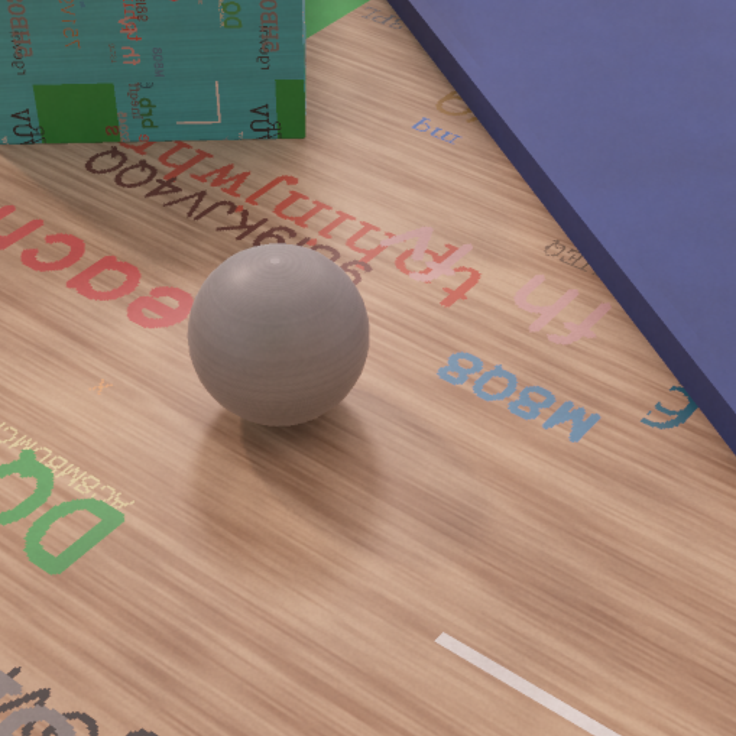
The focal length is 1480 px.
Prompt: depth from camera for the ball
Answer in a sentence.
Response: In camera coordinates, the ball has a depth of 326 millimeters.

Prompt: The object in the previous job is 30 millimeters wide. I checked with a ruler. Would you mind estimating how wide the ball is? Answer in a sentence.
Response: The ball measures 41 millimeters across.

